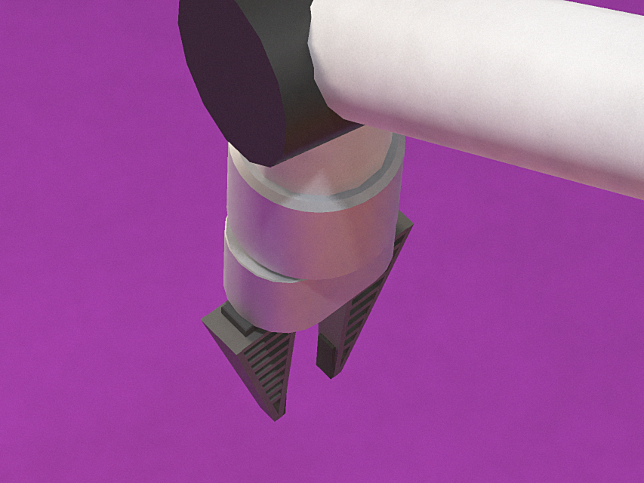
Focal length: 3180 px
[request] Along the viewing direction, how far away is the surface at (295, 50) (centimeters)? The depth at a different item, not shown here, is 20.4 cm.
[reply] 120.2 cm
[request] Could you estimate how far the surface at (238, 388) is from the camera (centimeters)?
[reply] 257.9 cm
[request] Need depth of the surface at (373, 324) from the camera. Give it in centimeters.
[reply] 263 cm
